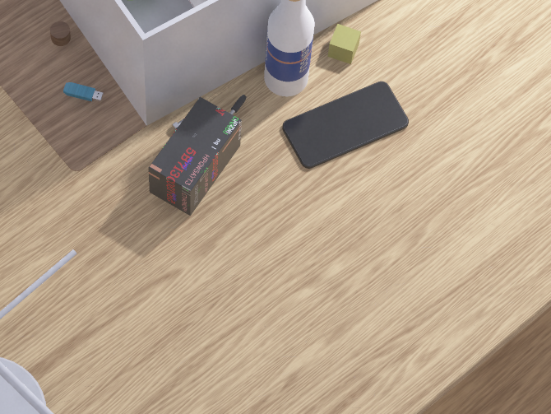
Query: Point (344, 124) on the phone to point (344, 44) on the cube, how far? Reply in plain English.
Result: Straight-line distance, point (344, 124) on the phone to point (344, 44) on the cube: 11 cm.
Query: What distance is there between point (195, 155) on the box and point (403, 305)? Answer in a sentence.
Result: A straight line from point (195, 155) on the box to point (403, 305) would be 33 cm long.
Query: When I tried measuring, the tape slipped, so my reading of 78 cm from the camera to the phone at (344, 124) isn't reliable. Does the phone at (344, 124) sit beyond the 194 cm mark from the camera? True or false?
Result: True
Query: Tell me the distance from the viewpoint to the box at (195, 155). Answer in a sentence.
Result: The box at (195, 155) has a depth from the camera of 238 cm.
